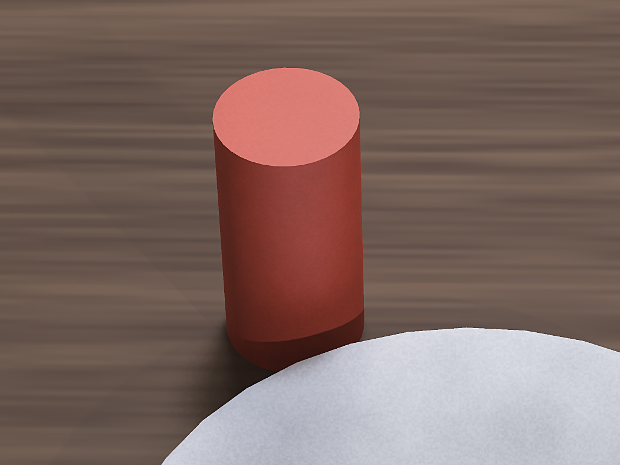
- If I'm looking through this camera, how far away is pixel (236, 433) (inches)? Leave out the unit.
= 26.3
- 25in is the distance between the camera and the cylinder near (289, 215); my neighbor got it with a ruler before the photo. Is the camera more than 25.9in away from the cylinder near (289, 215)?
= No
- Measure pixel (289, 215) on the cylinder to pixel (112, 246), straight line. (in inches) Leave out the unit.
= 3
